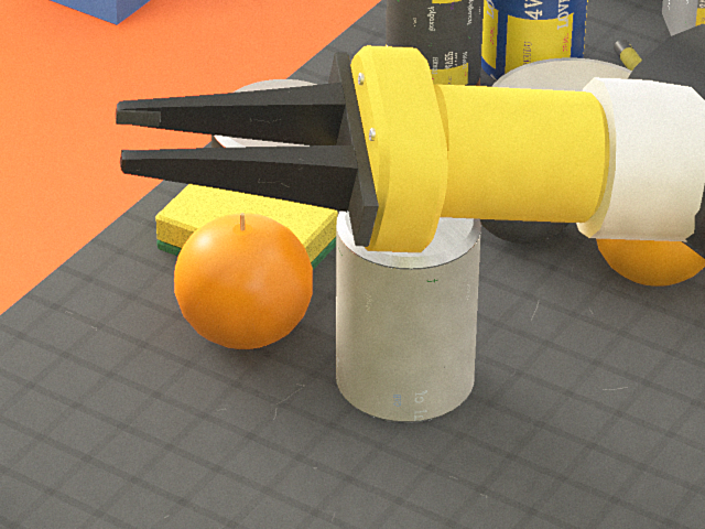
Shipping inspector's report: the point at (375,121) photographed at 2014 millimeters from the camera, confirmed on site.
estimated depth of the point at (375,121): 2014 millimeters.
